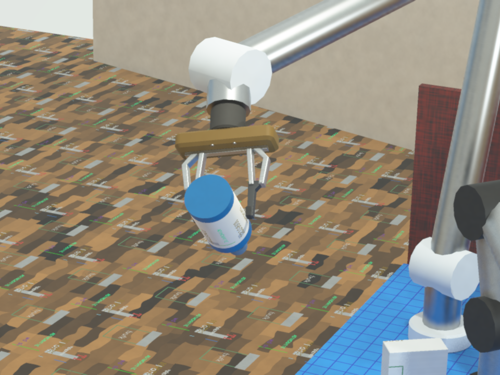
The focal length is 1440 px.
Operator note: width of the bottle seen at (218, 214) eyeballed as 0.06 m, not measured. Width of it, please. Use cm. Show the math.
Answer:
Distance ~ 204.7 cm
Edges: (199, 228), (239, 203)
Size in the image = sqrt((239 - 199)**2 + (228 - 203)**2) = 47 px
Actual size = distance * size in the image / focal length = 204.7 * 47 / 1440 = 6.7 cm
